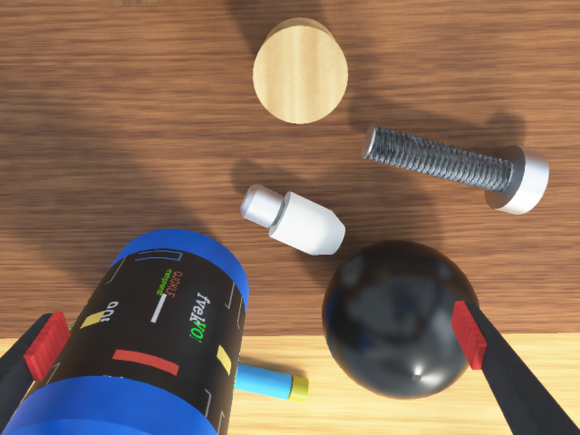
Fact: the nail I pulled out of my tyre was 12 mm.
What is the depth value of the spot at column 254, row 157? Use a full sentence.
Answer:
In camera coordinates, the spot at column 254, row 157 has a depth of 164 mm.
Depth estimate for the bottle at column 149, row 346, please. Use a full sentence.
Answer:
Measured from the camera, the bottle at column 149, row 346 is 124 mm away.
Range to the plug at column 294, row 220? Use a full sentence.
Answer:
The distance from the camera to the plug at column 294, row 220 is 157 mm.
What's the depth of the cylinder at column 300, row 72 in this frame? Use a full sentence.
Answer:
The cylinder at column 300, row 72 is at a depth of 121 mm.
